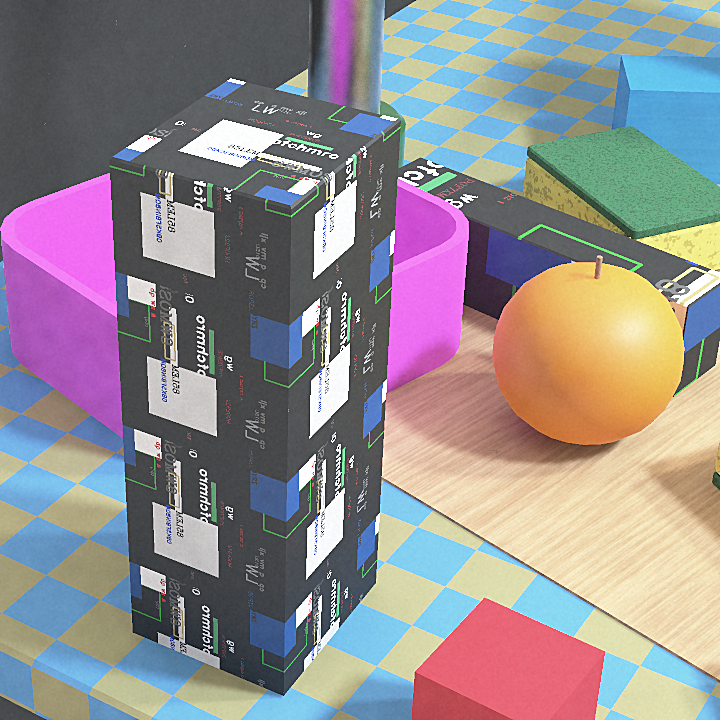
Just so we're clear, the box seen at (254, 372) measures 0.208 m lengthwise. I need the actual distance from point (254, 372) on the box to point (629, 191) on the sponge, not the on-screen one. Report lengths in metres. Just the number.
0.379
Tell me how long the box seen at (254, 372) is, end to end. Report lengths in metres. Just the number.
0.208
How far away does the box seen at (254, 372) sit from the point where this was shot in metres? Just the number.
0.526
